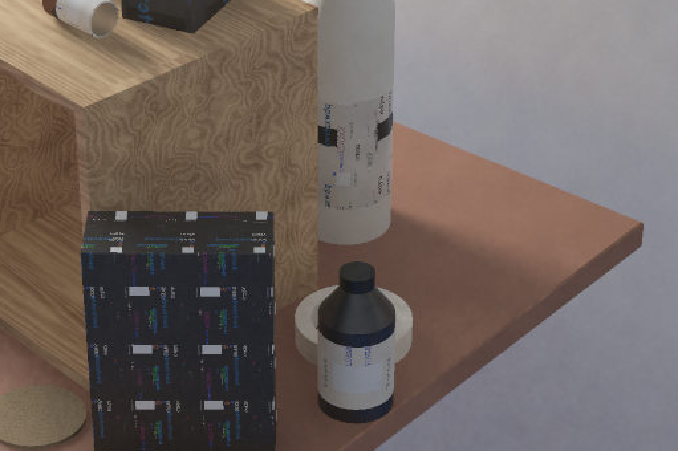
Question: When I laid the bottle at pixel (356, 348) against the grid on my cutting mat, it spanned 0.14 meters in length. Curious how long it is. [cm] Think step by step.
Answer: Real size = 14.0 cm (as stated)
Answer: 14.0 cm
